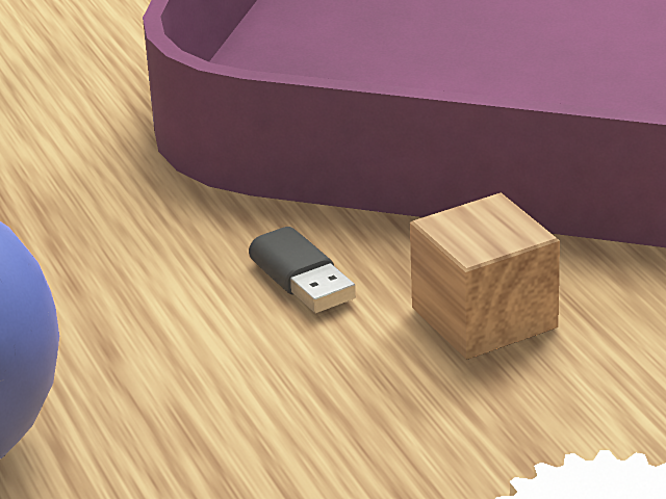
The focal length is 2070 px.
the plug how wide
1.4 cm
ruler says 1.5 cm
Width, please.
1.5 cm
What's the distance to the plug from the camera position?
56.8 cm
